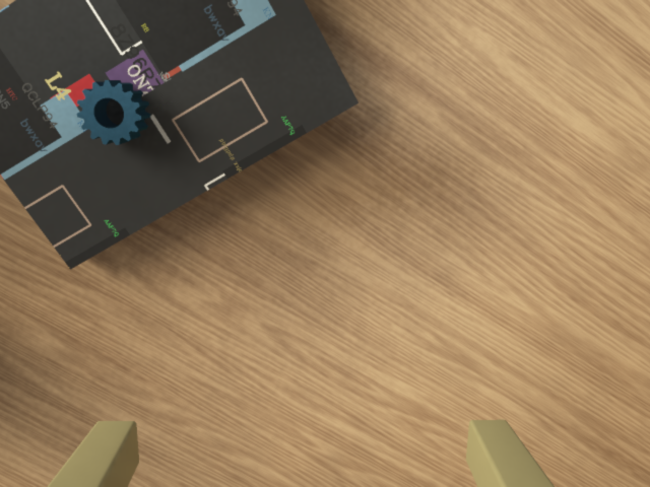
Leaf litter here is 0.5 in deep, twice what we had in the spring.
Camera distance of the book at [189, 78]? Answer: 11.2 in
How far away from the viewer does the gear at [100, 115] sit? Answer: 11 in
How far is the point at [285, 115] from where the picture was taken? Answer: 11.4 in
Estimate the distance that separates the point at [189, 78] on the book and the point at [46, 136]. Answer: 3.2 in
